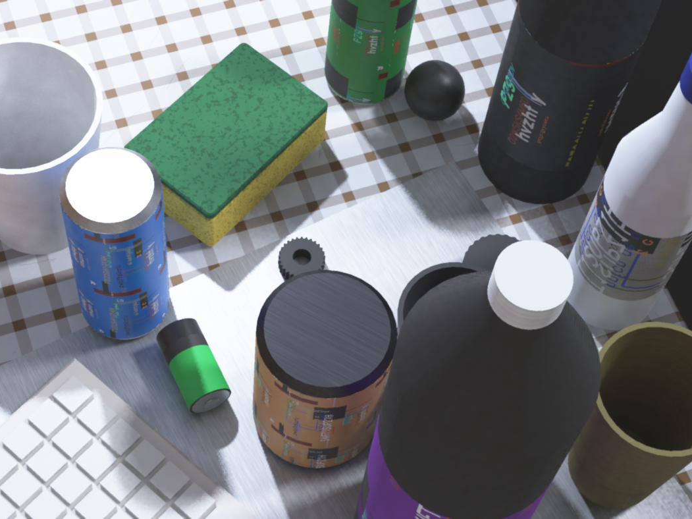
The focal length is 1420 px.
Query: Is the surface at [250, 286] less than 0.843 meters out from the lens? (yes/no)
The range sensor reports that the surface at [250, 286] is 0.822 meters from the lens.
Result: yes
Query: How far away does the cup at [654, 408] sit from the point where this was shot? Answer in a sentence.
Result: Relative to the camera, the cup at [654, 408] sits at a depth of 0.764 meters.
